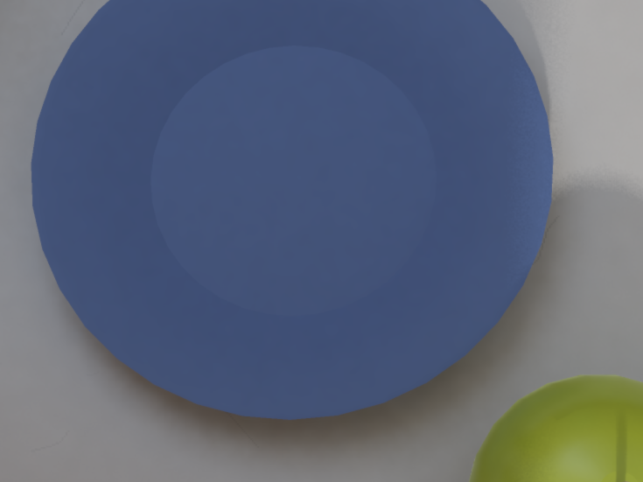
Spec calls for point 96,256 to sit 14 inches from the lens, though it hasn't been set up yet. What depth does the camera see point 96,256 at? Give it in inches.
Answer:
19.2 inches
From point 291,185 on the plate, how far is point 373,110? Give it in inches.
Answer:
1.4 inches
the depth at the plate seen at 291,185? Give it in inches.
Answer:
19.9 inches
